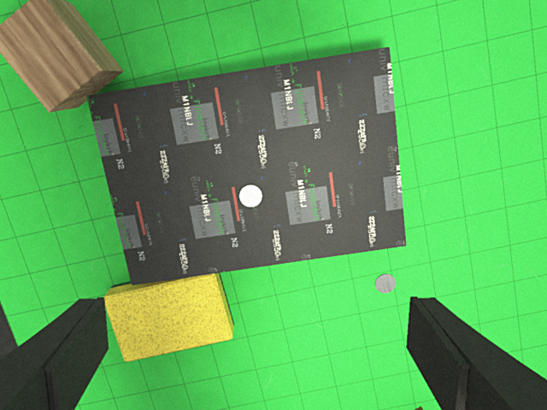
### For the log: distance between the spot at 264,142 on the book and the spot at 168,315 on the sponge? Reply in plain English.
approx 7 inches

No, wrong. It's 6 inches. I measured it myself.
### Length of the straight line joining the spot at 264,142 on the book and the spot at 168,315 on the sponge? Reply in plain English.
It's 6 inches.

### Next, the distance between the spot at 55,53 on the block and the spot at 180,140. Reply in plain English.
It comes to 4 inches.

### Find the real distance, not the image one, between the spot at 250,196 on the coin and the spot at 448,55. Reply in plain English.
I get 7 inches.

